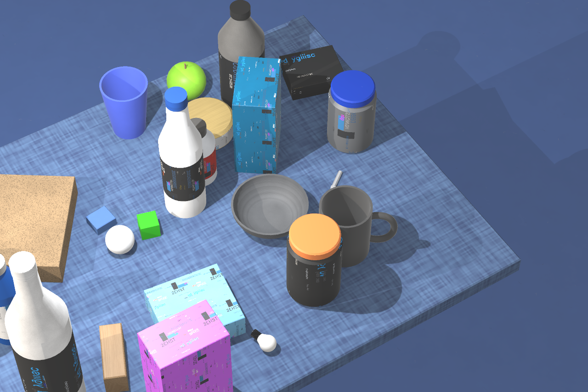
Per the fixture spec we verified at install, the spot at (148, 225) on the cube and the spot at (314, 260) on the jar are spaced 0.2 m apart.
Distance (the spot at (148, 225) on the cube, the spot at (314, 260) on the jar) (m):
0.2
